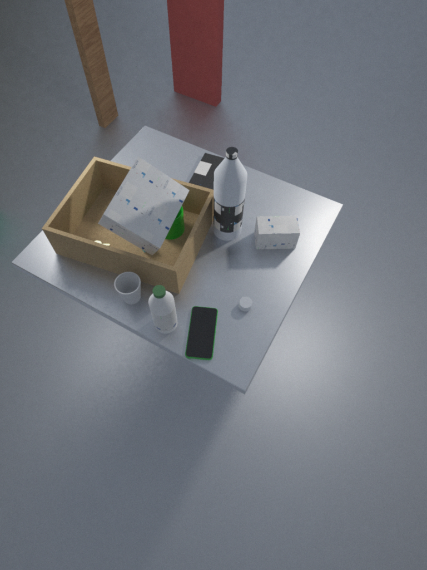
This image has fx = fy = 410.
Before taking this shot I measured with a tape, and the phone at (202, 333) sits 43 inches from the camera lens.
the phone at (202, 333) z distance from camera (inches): 43
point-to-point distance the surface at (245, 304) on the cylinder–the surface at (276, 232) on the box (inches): 9
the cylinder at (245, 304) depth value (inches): 44
